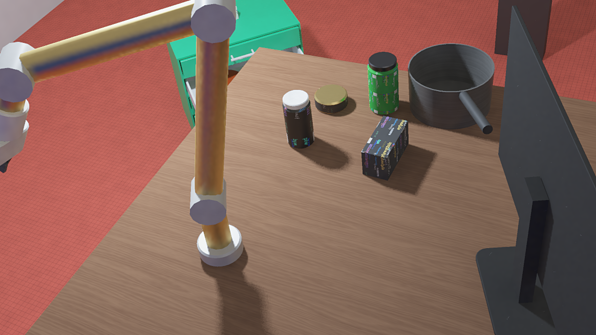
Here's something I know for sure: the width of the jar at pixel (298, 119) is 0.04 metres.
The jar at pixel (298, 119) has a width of 0.04 metres.
